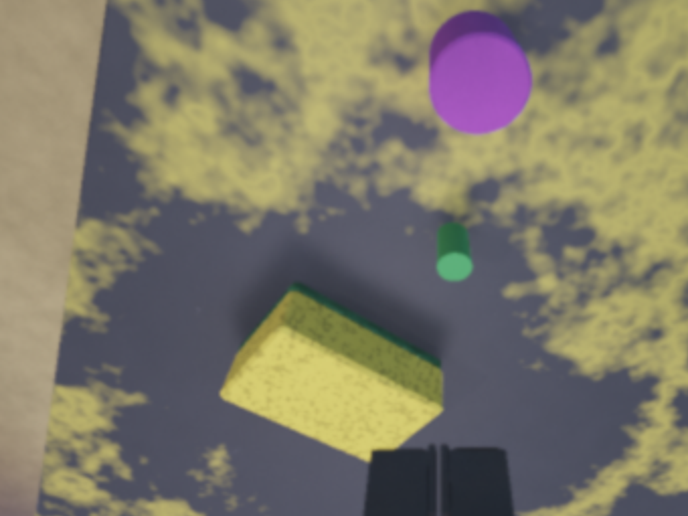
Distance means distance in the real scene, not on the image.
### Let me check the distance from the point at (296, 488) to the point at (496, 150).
28.8 cm

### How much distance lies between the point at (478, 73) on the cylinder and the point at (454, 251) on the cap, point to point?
8 cm

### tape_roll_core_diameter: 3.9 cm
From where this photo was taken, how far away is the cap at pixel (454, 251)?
20.6 cm

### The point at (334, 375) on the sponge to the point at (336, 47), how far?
14.7 cm

